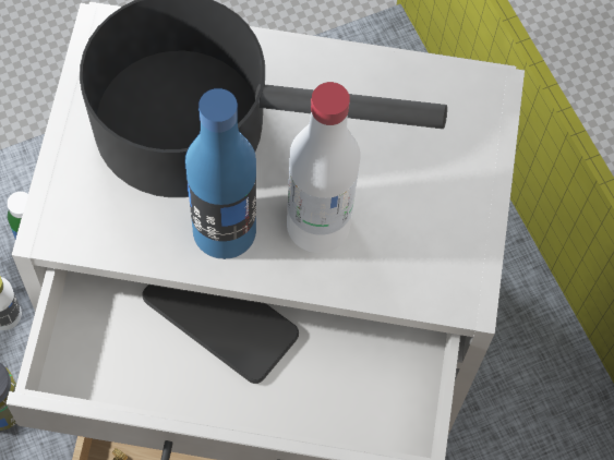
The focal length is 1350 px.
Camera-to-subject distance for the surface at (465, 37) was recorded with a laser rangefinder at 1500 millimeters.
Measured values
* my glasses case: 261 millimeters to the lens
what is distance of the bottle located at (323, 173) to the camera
965 millimeters
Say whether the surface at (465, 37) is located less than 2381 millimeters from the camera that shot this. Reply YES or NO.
YES
